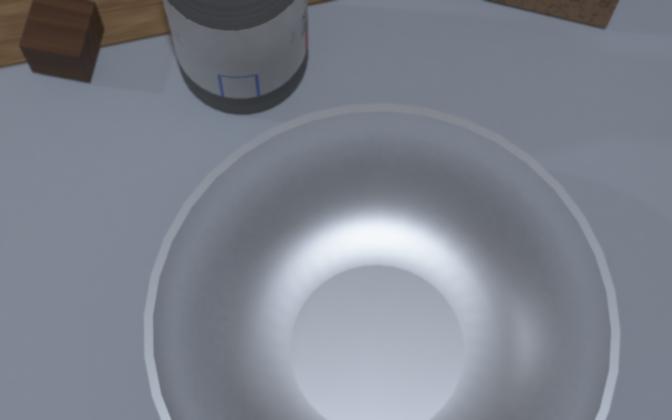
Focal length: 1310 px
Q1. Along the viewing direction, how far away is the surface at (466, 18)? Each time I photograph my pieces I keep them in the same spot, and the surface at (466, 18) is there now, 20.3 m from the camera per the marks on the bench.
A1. I think there's been a mix-up: it looks like 20.3 in, not 20.3 m.

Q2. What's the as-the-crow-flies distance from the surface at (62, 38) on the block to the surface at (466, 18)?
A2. 6.1 in

